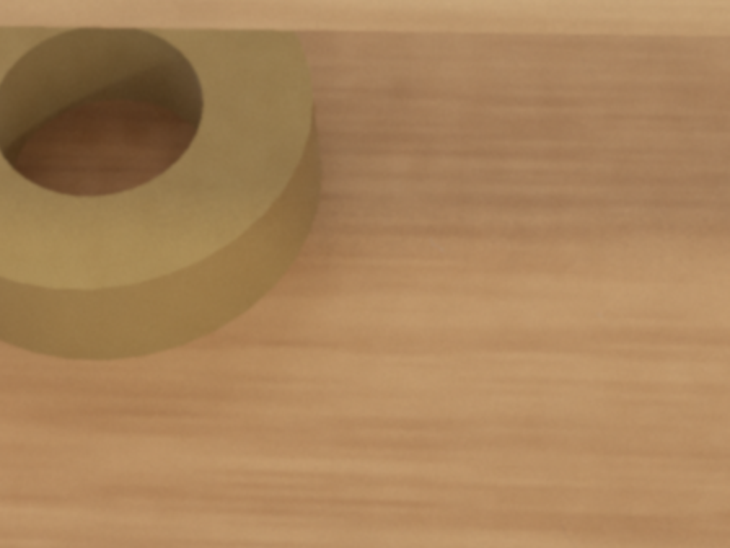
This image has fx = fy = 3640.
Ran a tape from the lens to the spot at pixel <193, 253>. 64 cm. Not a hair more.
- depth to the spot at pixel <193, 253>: 64 cm
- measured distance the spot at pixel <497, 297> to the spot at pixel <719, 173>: 5 cm
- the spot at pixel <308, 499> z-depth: 64 cm
